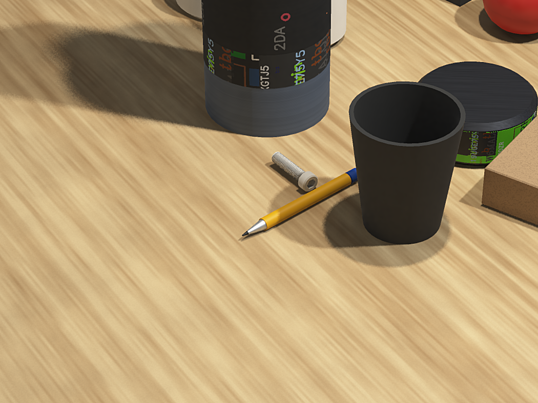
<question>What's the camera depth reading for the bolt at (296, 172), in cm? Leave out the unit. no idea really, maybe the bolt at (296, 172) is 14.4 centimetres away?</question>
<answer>108.3</answer>
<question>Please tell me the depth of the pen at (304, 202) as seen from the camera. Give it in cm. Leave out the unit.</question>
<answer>105.9</answer>
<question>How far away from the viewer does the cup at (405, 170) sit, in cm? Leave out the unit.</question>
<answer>99.3</answer>
